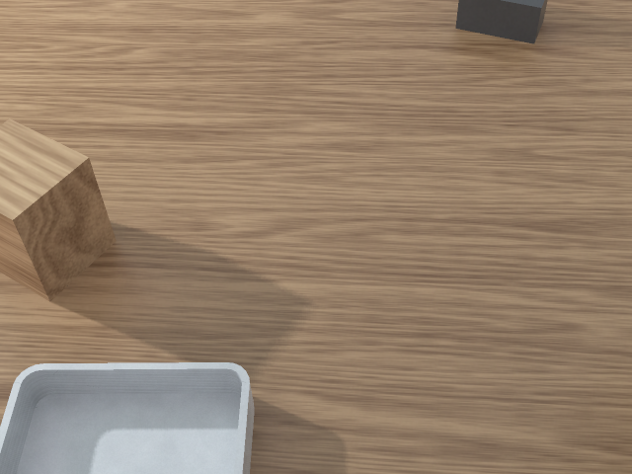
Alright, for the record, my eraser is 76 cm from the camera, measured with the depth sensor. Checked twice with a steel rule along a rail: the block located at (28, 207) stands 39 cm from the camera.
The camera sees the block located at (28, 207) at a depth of 39 cm.
